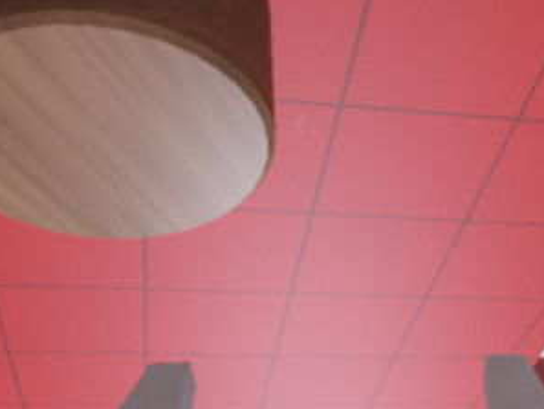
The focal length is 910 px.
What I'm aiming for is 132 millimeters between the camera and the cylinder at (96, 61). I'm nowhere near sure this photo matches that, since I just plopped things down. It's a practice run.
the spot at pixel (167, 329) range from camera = 260 millimeters
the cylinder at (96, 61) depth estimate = 131 millimeters
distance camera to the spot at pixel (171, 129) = 143 millimeters
